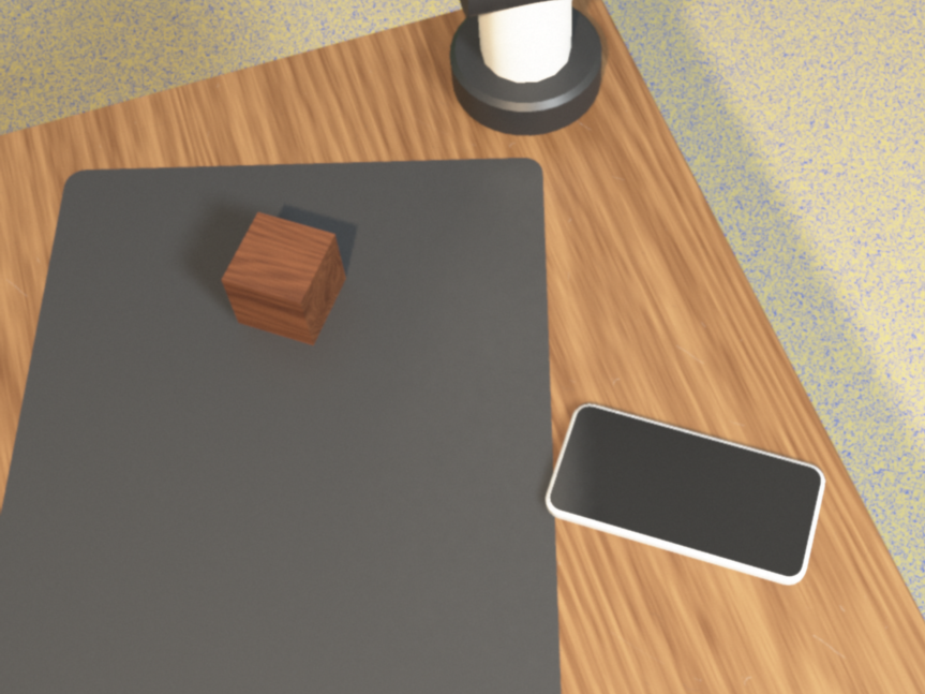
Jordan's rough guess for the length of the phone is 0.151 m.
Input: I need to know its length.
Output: 0.153 m.
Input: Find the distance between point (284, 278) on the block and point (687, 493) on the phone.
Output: 0.274 m.
